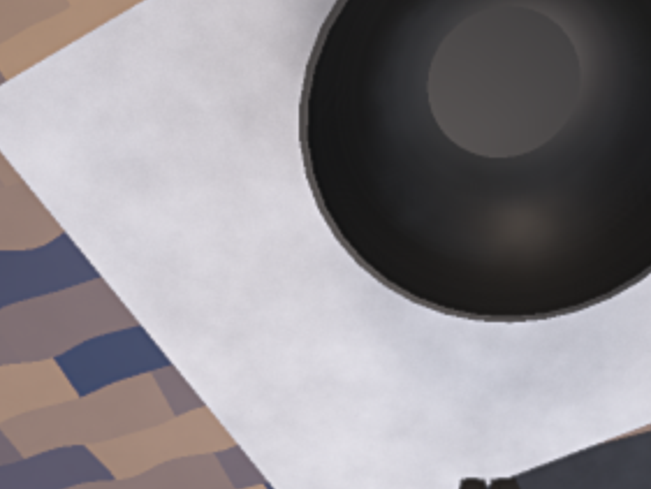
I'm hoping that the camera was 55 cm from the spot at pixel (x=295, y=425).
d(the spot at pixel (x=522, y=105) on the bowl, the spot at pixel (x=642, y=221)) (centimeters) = 7.2
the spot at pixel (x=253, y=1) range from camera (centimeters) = 36.8
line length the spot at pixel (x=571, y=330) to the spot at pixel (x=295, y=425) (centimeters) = 15.7
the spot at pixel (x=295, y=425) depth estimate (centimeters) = 47
